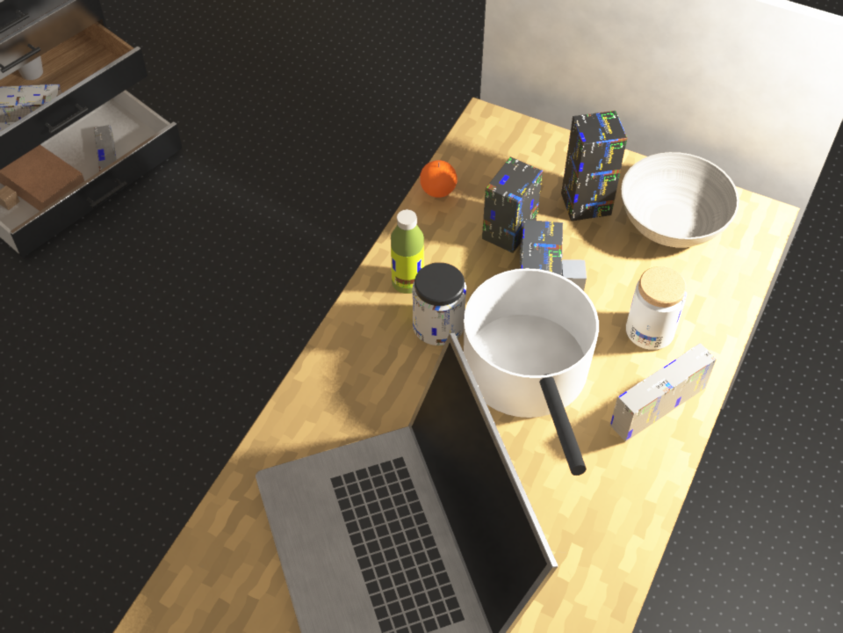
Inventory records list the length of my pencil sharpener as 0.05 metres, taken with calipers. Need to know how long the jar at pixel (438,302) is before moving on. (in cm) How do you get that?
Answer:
Depth ~ 177.5 cm
Endpoints: (439, 262), (439, 345)
Size in pixels = 345 - 262 = 83 px
Focal length ~ 1140 px
Real size = depth * size in pixels / focal length = 177.5 * 83 / 1140 = 12.9 cm
